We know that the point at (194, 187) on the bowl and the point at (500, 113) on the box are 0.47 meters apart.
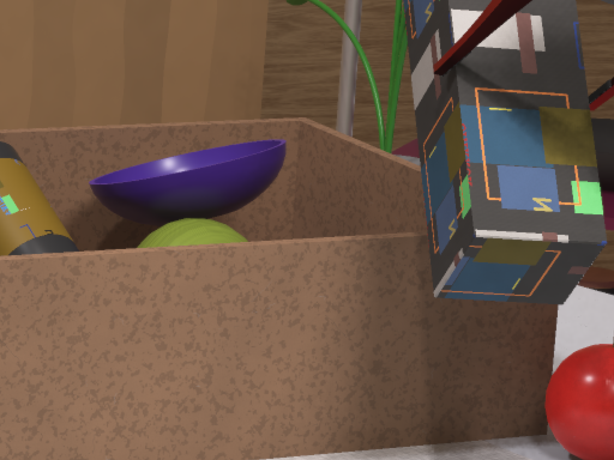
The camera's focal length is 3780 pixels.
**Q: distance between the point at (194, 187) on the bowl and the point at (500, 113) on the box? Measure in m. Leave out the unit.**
0.47

